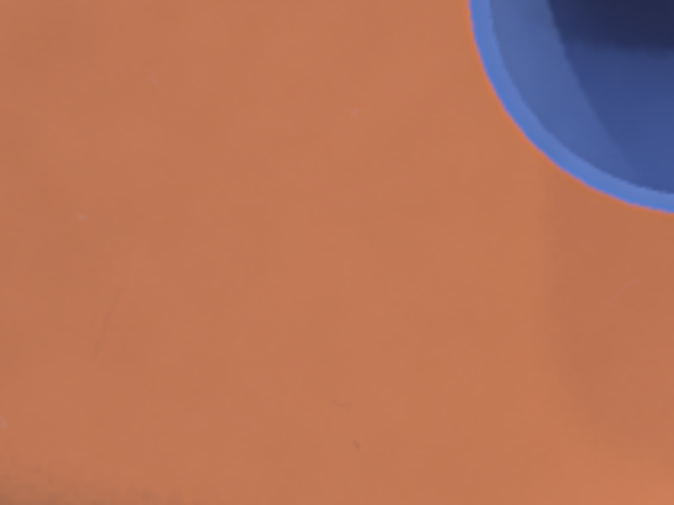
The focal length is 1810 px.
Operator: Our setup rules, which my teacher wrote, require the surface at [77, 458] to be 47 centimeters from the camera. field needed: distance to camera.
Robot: ~40.5 centimeters
